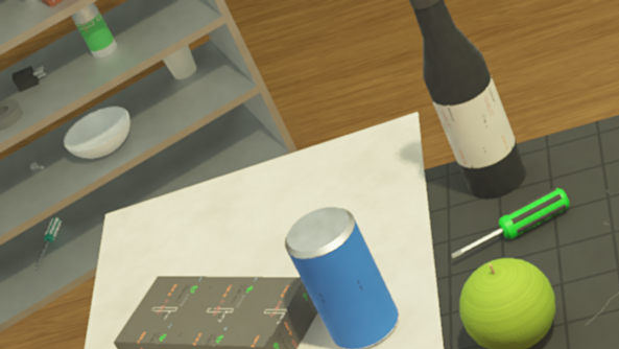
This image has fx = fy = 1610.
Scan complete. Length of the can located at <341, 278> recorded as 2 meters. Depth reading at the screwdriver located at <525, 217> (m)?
1.49 meters
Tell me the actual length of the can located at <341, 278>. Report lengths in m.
2 meters can't be right. It looks like about 0.13 meters.
